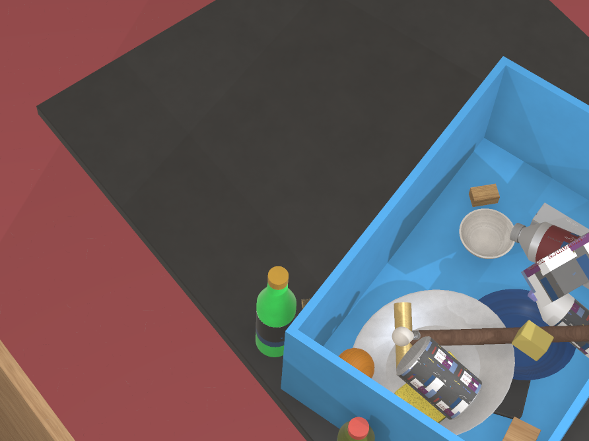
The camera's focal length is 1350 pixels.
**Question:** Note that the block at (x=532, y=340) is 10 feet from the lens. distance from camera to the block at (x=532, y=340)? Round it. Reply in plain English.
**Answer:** That's given as 10 feet.

